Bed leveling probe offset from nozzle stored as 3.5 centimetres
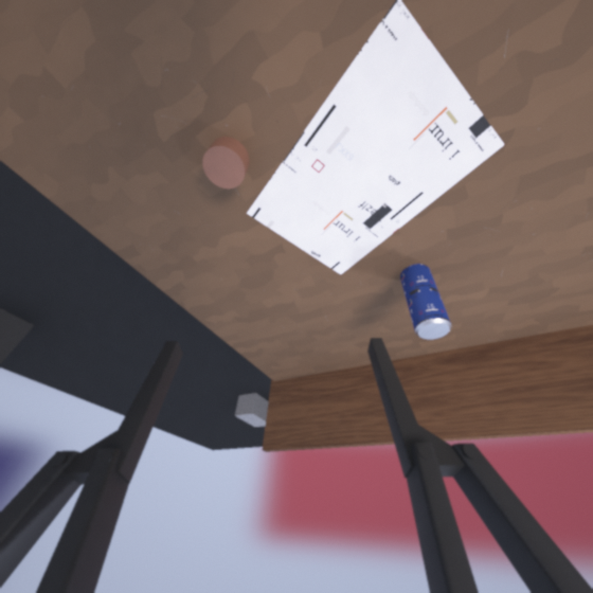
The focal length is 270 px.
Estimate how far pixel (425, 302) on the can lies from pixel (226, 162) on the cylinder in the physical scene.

approx 35.7 centimetres

